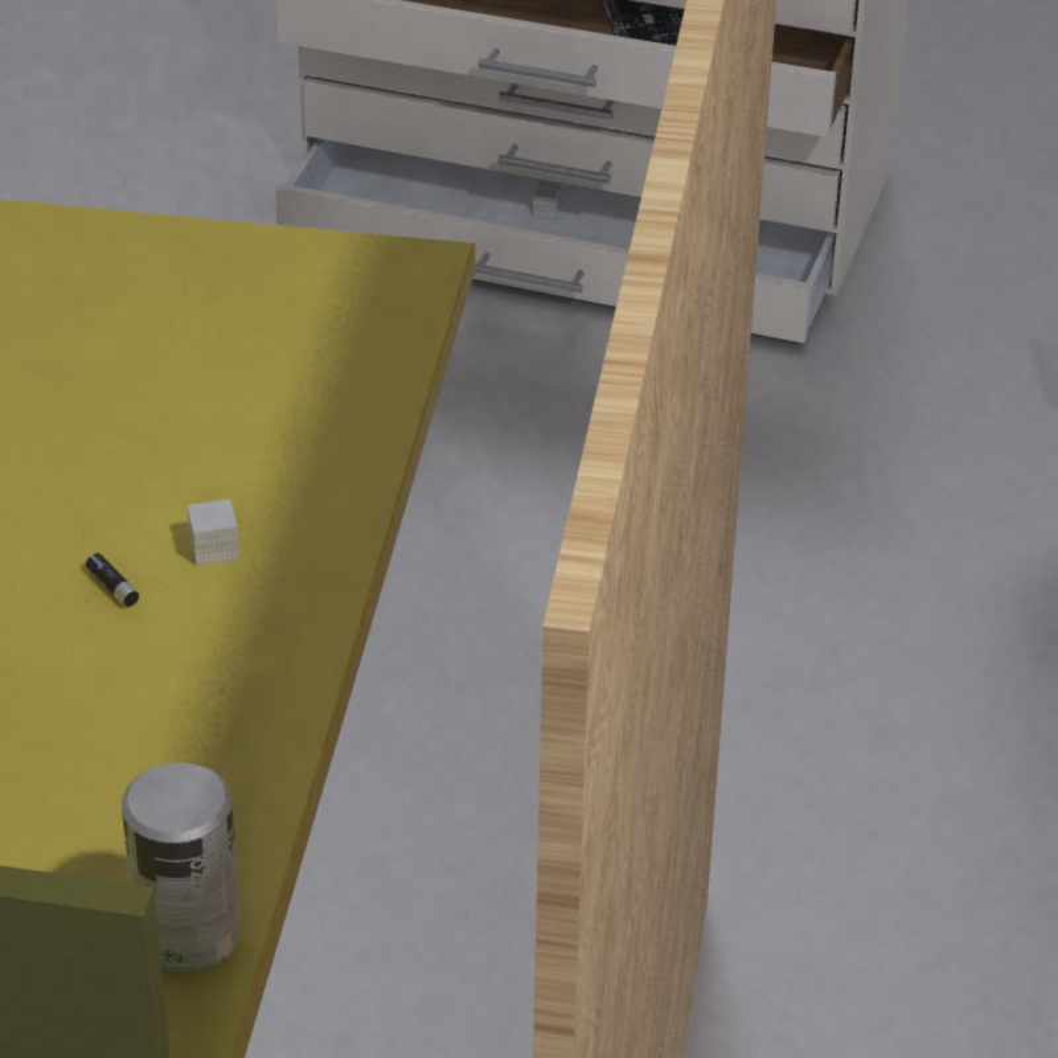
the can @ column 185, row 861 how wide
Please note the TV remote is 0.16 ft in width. About 0.2 ft
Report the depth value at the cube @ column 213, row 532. About 7 ft
